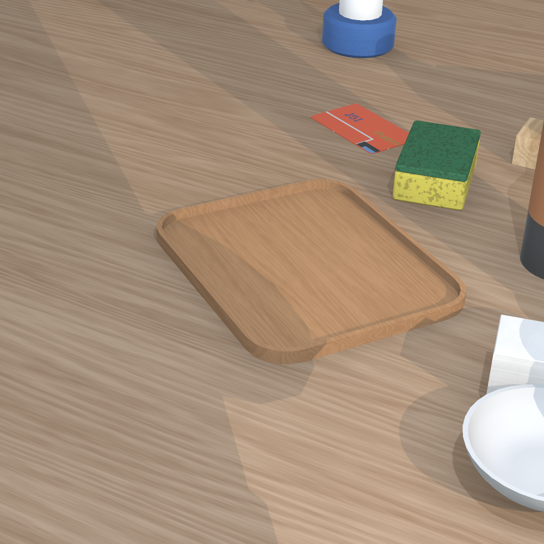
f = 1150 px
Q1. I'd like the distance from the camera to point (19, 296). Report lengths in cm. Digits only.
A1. 77.4

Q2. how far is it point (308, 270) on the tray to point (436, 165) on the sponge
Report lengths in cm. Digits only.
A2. 15.1

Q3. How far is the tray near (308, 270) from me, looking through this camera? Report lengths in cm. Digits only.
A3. 80.9

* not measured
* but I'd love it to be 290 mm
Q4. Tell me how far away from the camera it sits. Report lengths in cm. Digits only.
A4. 80.9

